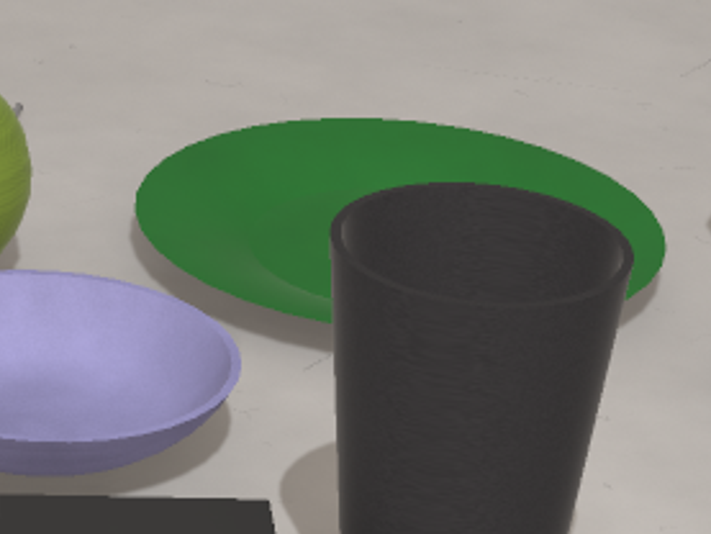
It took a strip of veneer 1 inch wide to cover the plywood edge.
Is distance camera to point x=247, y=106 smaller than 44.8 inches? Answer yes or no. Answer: no
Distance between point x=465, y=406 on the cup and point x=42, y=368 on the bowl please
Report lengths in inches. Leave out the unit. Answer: 8.5
